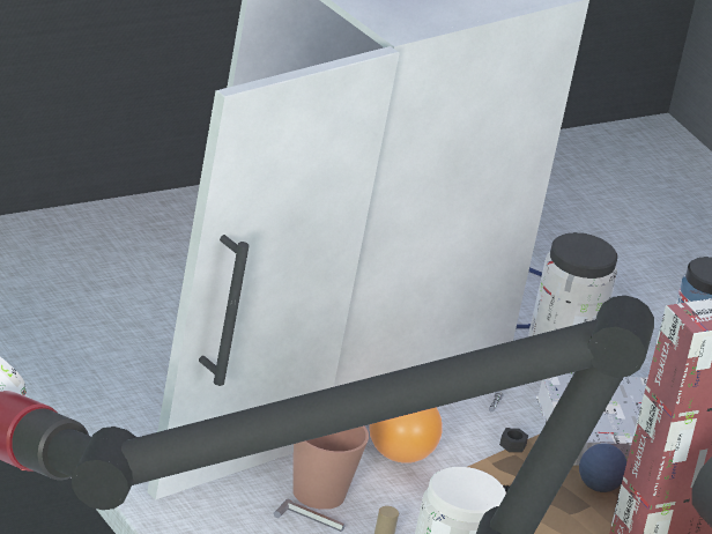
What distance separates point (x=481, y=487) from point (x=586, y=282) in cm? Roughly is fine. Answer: Somewhere around 45 cm.
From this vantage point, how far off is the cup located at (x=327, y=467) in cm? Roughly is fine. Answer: 384 cm or so.
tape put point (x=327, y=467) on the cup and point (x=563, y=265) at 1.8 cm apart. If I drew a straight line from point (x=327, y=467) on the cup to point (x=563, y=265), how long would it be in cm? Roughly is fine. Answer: It looks closer to 41 cm, so I'd double-check that 1.8 cm.
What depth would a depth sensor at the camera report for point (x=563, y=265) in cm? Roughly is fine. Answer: It's 409 cm away.
